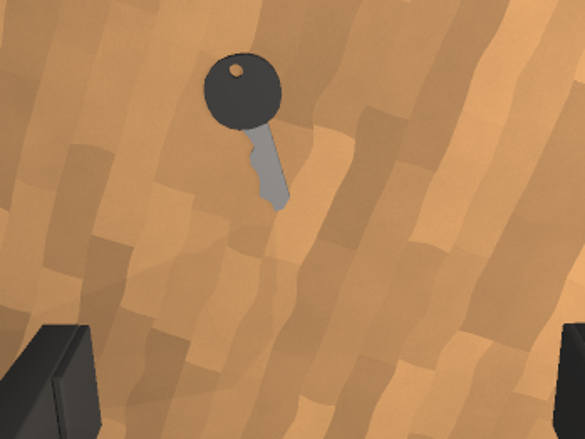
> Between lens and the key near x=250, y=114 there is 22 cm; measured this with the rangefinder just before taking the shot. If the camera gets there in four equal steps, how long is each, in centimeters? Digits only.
5.5
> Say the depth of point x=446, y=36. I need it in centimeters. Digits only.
21.2
